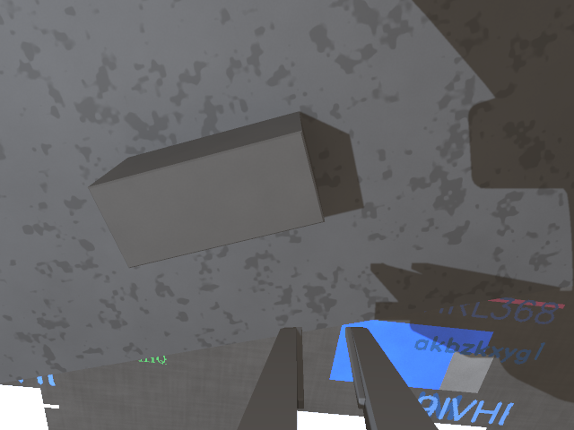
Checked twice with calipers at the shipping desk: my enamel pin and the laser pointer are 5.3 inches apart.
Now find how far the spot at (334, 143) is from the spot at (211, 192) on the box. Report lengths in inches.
3 inches.
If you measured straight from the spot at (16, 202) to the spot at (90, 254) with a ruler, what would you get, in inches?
2 inches.
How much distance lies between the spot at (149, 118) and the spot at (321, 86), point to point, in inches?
3.6 inches.
